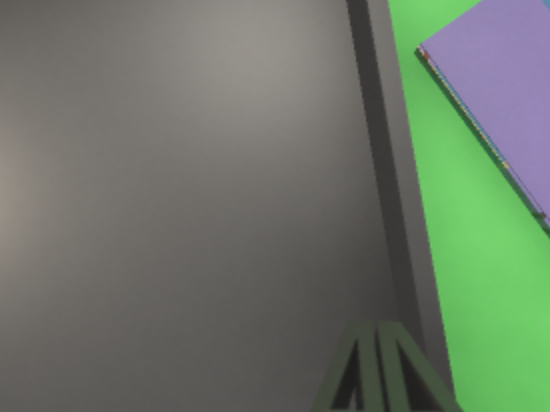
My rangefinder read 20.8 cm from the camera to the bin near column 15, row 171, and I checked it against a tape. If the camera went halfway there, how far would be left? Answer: Going by the figure you gave, it's 10.4 cm.
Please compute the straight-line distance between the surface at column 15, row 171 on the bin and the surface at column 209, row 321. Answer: Straight line: 8.1 cm.
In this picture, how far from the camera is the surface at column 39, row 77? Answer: 20.7 cm.
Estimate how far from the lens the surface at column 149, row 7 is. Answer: 20.2 cm.
